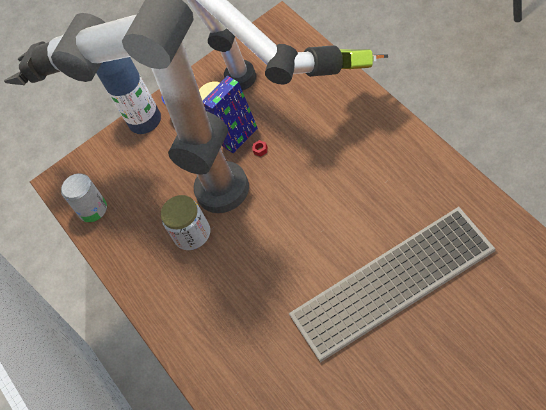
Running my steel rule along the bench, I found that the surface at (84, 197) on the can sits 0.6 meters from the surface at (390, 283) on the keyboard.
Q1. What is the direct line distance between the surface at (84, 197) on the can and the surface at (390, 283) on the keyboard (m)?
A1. 0.6 meters

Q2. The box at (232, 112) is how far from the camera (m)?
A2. 1.82 meters

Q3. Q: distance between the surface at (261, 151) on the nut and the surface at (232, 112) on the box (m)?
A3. 0.1 meters

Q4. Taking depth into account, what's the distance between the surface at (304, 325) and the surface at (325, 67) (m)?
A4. 0.46 meters

